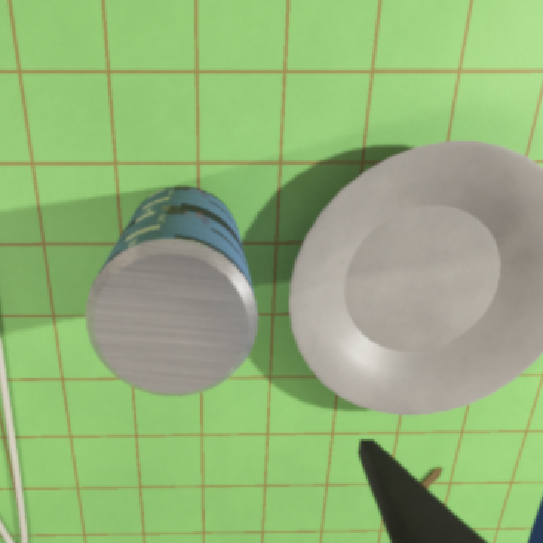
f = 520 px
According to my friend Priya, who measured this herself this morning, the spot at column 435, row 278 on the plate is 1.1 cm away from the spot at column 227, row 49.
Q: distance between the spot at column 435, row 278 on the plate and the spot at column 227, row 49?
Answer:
Roughly 17.7 cm. The 1.1 cm figure must have the wrong number or unit.
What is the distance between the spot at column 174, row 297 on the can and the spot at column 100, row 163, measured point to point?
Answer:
13.5 cm
